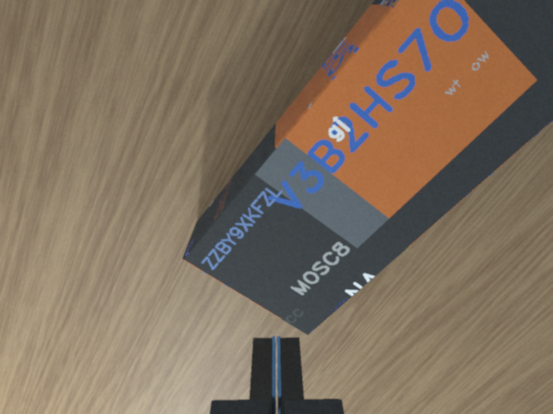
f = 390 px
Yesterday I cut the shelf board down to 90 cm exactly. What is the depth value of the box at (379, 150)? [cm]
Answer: about 16.5 cm
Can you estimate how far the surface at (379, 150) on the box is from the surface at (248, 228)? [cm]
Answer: about 6.9 cm
